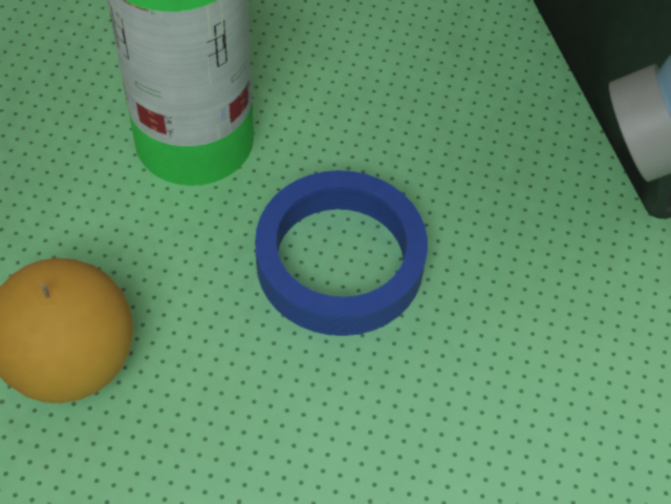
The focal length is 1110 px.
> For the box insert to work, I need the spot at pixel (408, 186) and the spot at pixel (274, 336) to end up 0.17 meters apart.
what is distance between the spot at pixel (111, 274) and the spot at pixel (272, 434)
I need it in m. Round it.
0.14 meters
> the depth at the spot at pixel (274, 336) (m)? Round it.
0.64 meters
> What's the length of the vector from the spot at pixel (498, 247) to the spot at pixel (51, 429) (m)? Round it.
0.28 meters
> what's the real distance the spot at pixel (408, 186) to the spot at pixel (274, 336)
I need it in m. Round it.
0.13 meters
